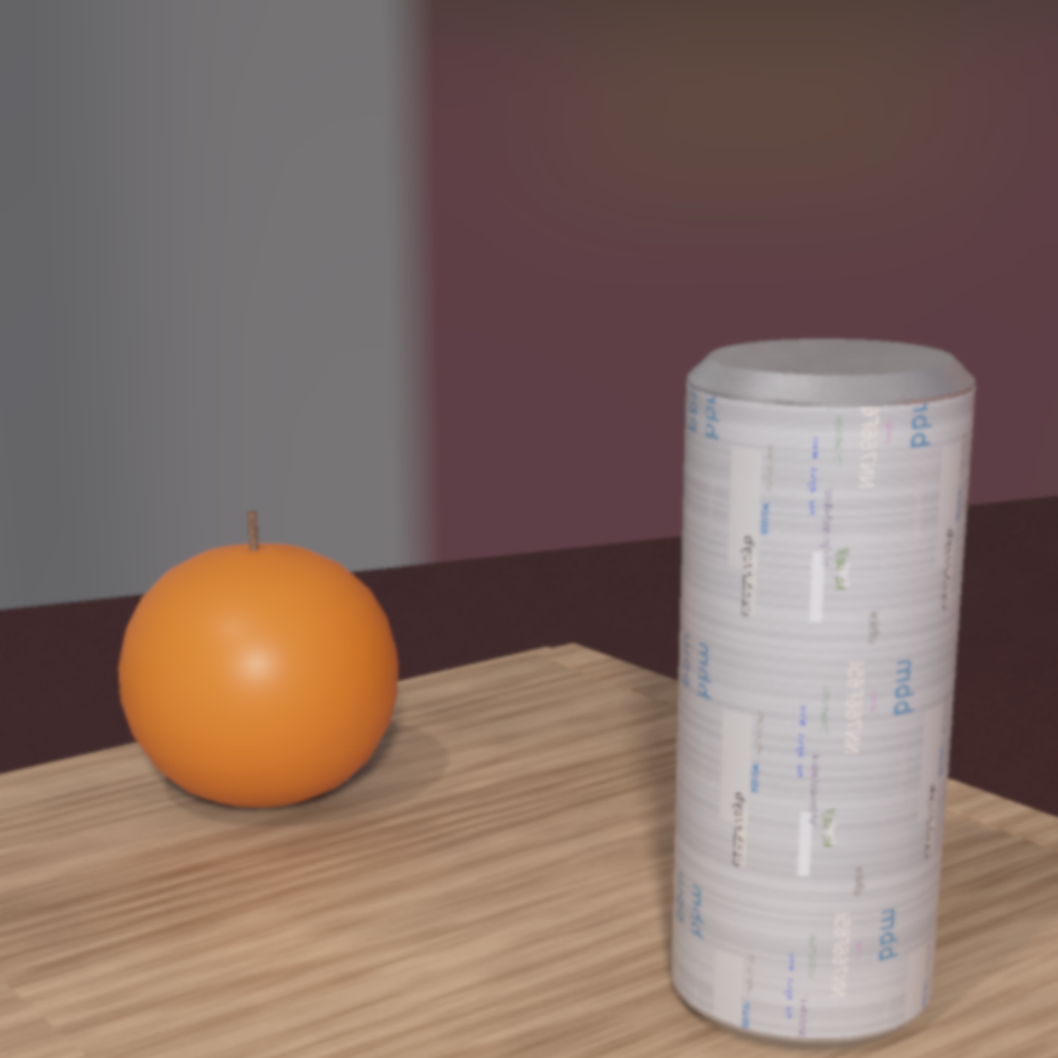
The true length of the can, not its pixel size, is 13.9 centimetres.
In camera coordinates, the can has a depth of 35.8 centimetres.
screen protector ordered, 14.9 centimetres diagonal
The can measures 5.1 centimetres across.
